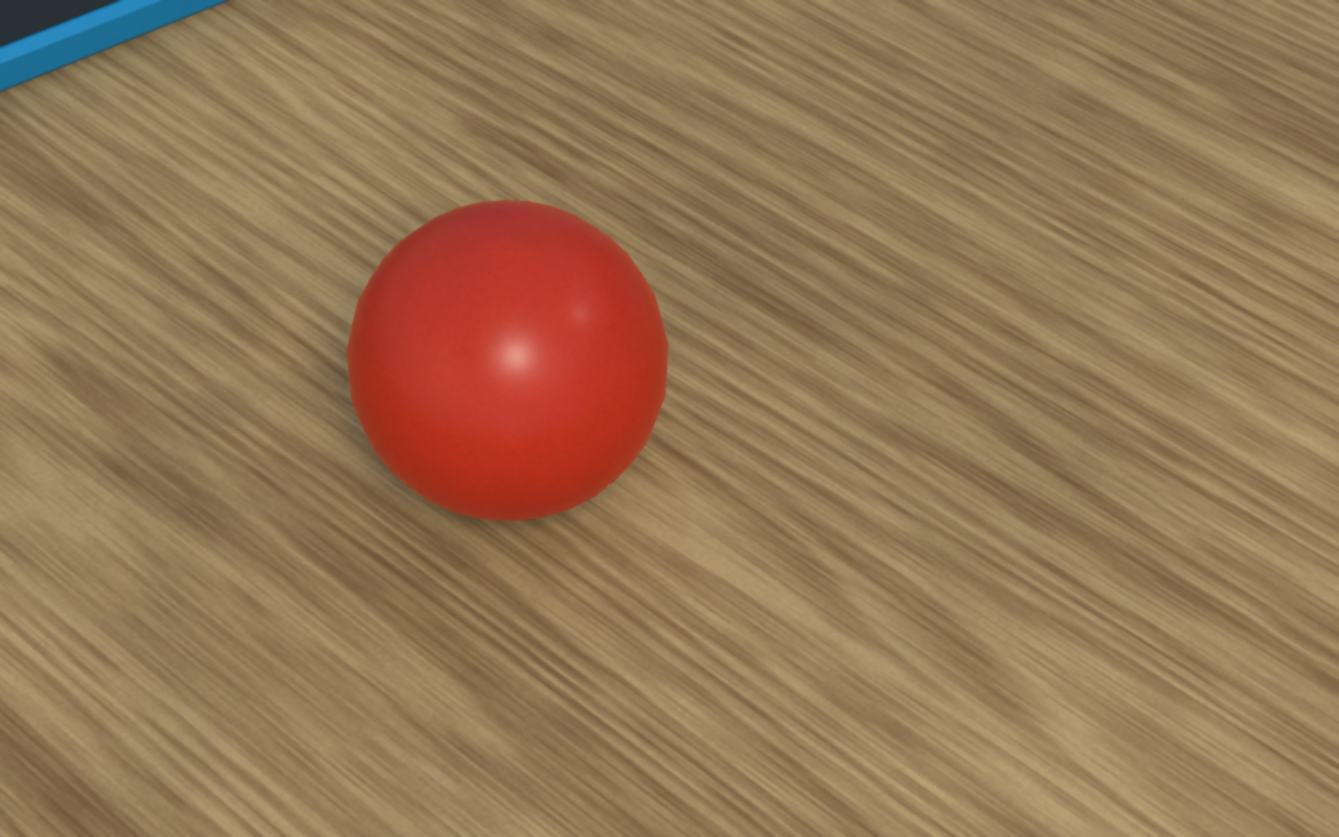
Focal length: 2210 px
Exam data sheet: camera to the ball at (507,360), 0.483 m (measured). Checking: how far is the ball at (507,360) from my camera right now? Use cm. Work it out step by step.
Depth = 48.3 cm (given)
So the depth is 48.3 cm.
